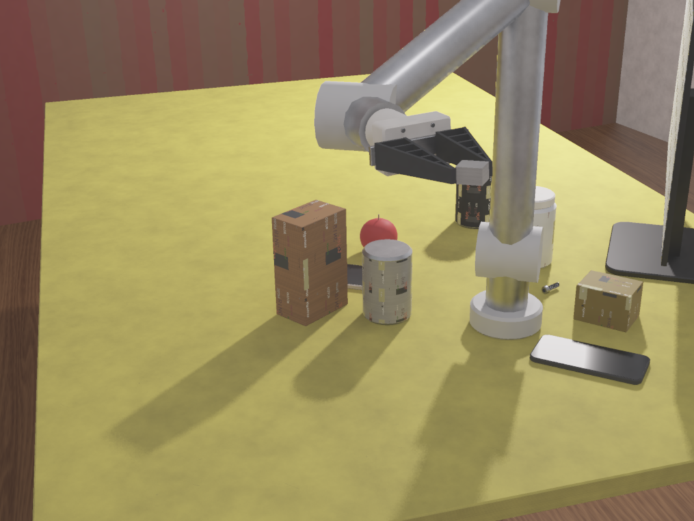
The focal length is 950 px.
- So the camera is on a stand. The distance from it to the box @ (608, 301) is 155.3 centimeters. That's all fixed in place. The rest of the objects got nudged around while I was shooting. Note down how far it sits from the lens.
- 155.3 centimeters
